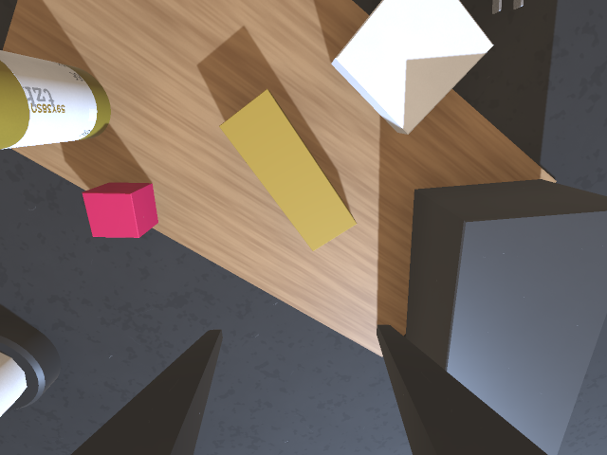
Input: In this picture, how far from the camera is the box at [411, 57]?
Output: 0.171 meters.
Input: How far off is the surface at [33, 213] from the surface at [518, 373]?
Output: 0.363 meters.
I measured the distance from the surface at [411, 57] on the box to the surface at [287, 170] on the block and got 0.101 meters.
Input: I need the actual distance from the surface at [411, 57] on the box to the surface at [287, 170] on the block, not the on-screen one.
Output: 0.101 meters.
